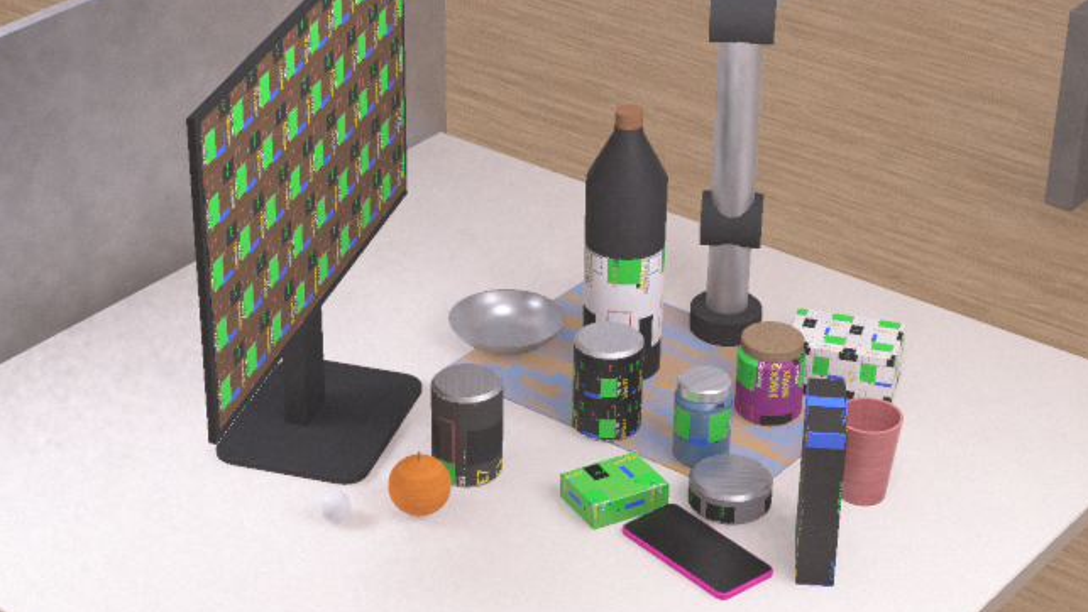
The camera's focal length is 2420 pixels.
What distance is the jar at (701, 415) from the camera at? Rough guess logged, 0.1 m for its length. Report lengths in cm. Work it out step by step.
Real size ≈ 9.8 cm
Edge pixels: (700, 461), (705, 366)
Size in pixels = √((705 − 700)² + (461 − 366)²) = 95 px
Distance = focal length × real size / size in pixels = 2420 × 9.8 / 95 = 249.6 cm
